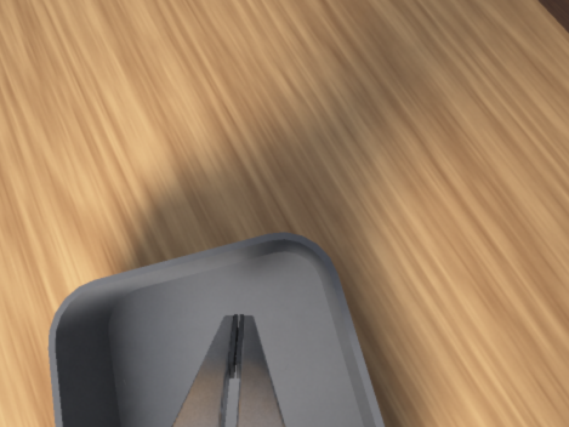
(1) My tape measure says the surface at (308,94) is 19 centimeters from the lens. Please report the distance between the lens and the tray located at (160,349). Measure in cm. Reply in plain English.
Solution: The depth is 15.5 centimetres.
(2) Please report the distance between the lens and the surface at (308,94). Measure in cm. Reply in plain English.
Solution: 19 centimetres, as you mentioned.
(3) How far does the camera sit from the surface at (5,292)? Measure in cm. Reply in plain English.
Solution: 16.5 centimetres from the camera.
